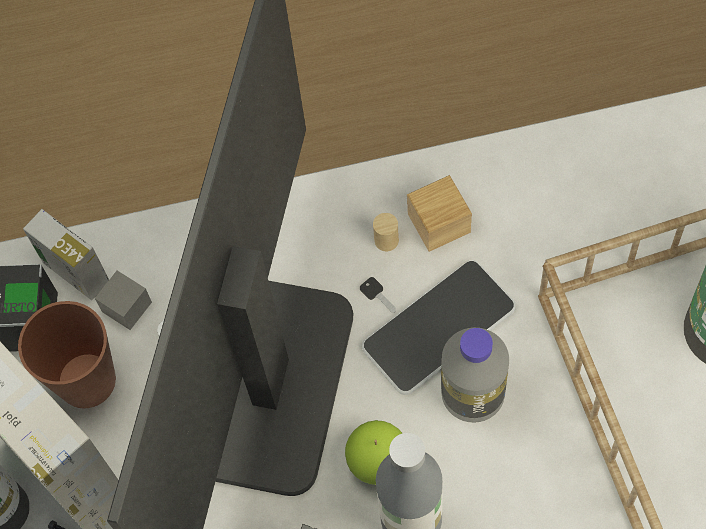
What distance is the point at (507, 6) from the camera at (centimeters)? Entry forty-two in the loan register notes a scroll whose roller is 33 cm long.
277
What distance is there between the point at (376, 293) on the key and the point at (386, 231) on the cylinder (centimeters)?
7
